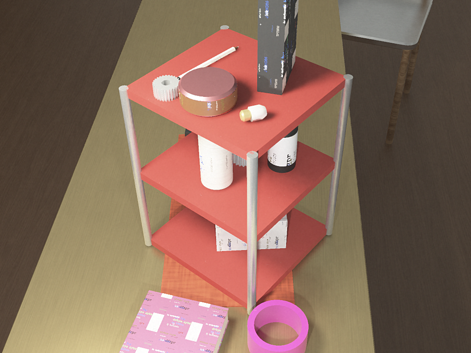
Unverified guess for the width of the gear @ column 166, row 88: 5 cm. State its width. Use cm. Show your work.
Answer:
Distance from the camera ≈ 90.4 cm
Opposite edges: (152, 88), (178, 88)
Span in the image = 178 - 152 = 26 px
Focal length ≈ 620 px
Real span = distance from the camera × span in the image / focal length = 90.4 × 26 / 620 = 3.8 cm
